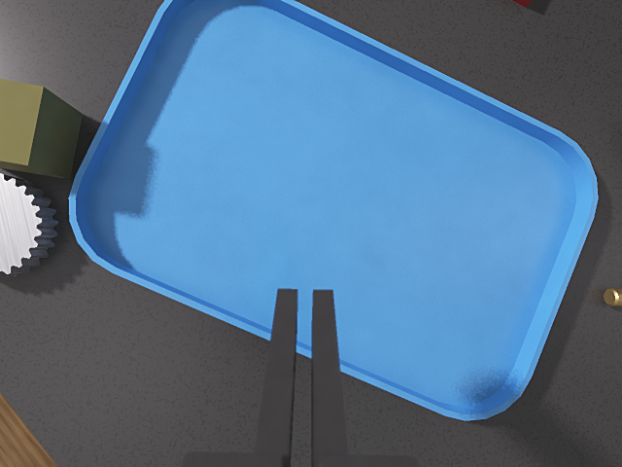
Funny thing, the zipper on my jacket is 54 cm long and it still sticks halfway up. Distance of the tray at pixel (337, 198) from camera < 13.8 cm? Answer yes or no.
no
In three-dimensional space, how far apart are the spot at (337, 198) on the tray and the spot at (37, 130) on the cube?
approximately 13 cm
